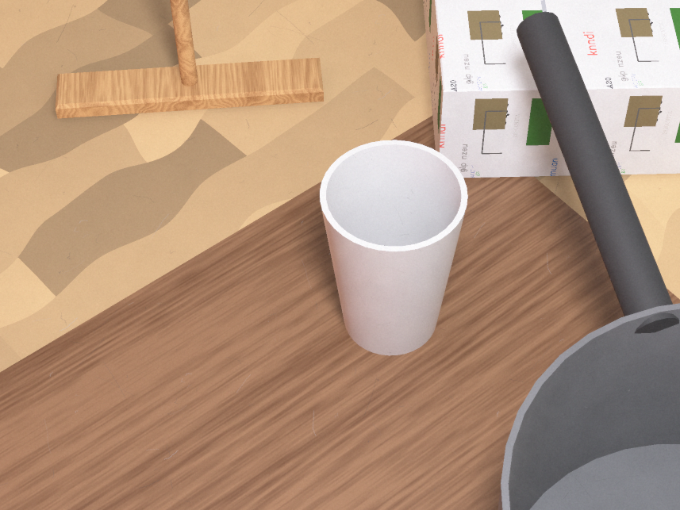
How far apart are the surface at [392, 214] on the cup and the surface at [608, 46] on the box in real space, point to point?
The straight-line distance between the surface at [392, 214] on the cup and the surface at [608, 46] on the box is 0.163 m.
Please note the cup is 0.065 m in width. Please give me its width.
The width of the cup is 0.065 m.
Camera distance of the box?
The z-distance from the camera to the box is 0.783 m.
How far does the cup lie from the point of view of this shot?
Measured from the camera, the cup is 0.729 m away.
